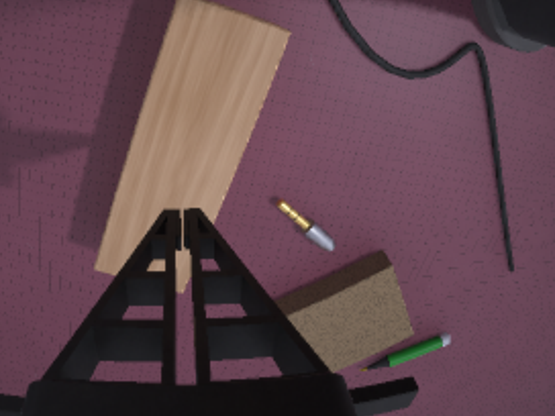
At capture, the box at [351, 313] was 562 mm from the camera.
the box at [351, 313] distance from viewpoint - 562 mm
